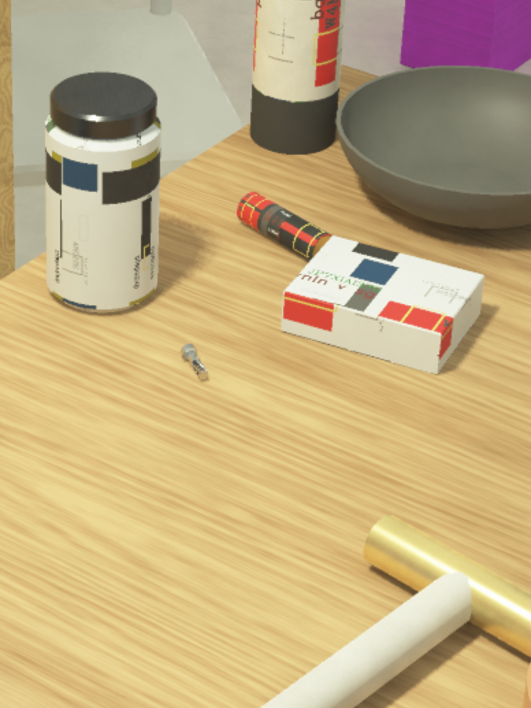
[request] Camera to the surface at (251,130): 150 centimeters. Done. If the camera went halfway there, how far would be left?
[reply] 75 centimeters
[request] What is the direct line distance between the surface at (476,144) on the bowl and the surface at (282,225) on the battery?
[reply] roughly 19.9 centimeters
